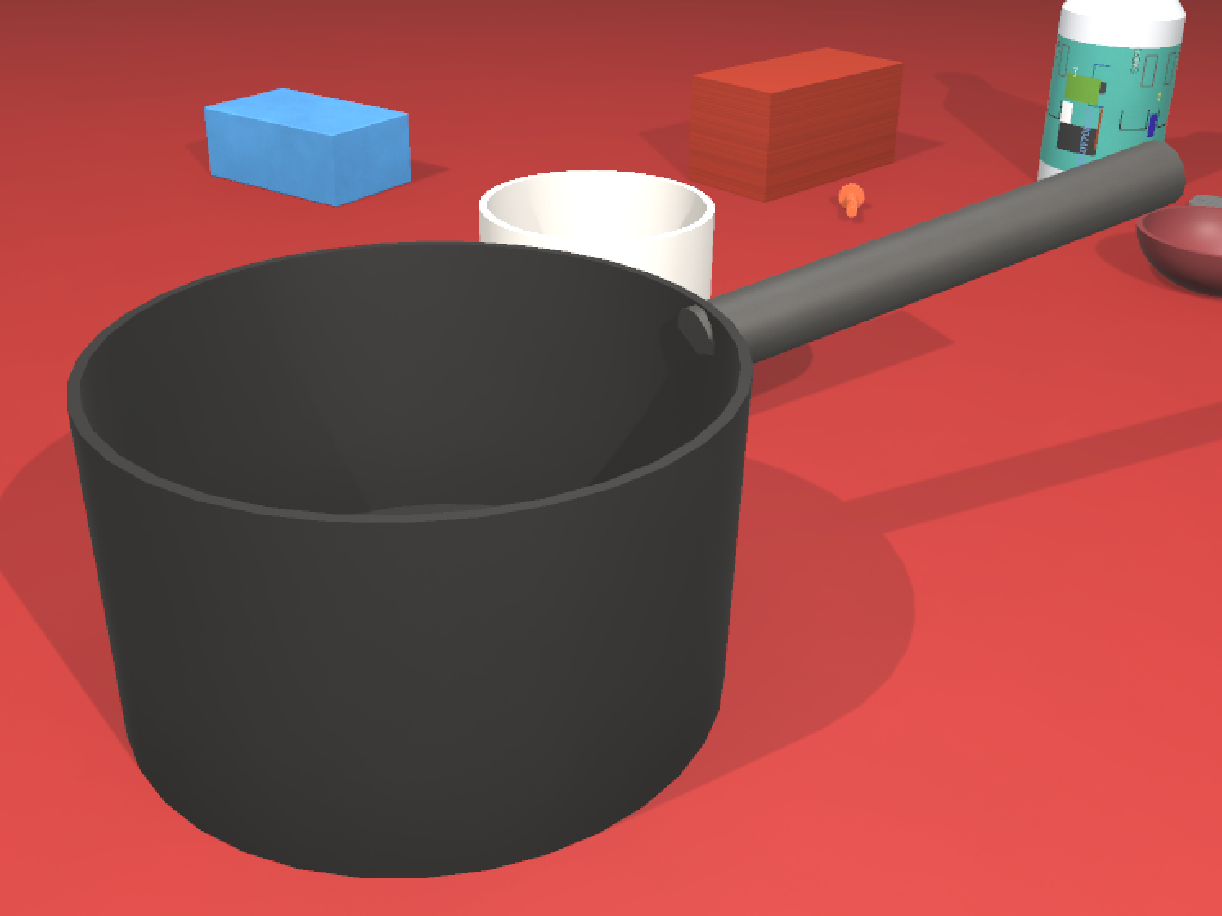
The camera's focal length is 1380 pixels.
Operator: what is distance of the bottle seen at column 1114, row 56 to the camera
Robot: Somewhere near 76.8 cm.
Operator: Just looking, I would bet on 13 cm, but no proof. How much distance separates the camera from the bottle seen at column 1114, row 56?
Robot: Close to 76.8 cm.
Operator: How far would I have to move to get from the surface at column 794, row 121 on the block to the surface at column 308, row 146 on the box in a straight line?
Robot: Around 27.3 cm.
